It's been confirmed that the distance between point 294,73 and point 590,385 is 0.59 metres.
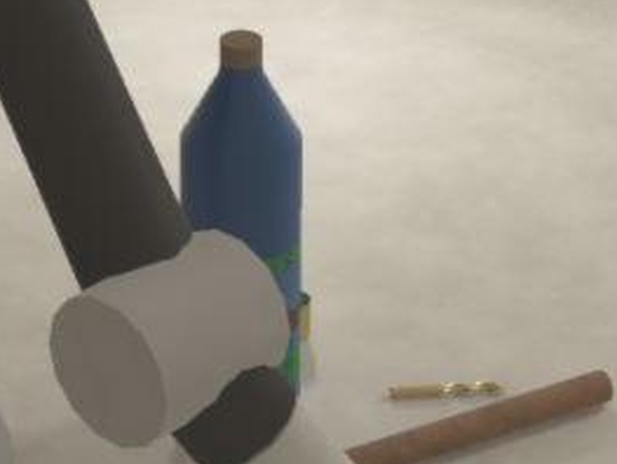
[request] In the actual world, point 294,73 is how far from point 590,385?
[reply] 0.59 metres
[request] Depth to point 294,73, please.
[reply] About 2.92 metres
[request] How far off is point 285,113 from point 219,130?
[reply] About 0.05 metres
